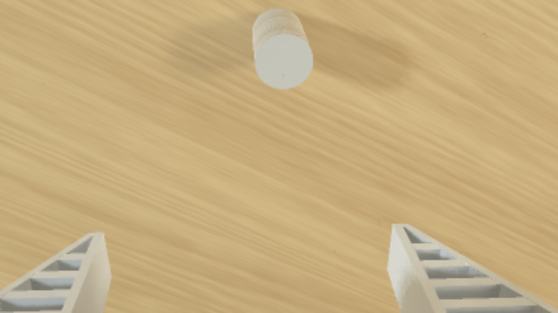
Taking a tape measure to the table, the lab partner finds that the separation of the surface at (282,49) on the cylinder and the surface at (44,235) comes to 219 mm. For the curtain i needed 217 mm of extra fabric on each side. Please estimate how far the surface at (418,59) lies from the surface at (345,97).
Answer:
47 mm.
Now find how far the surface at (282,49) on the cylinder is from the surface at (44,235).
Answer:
219 mm.
